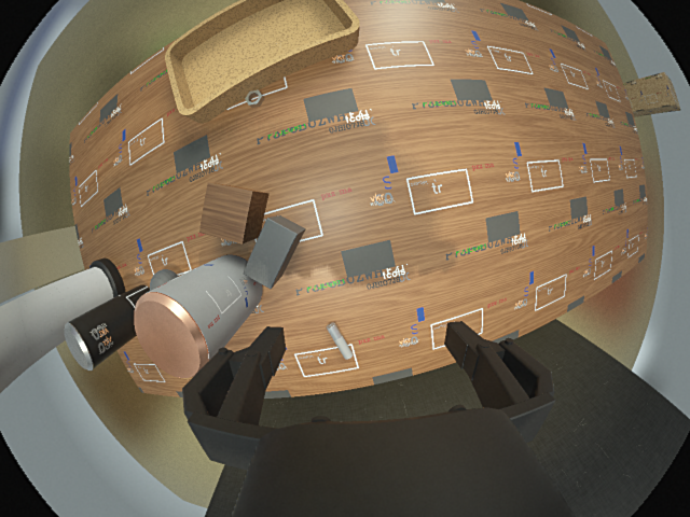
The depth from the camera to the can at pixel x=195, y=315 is 4.8 inches.
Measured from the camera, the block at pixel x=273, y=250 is 7.3 inches away.
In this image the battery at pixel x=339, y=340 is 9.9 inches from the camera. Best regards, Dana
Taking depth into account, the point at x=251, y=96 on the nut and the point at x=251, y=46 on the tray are 2.9 inches apart.
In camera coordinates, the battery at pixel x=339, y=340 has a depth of 9.9 inches.
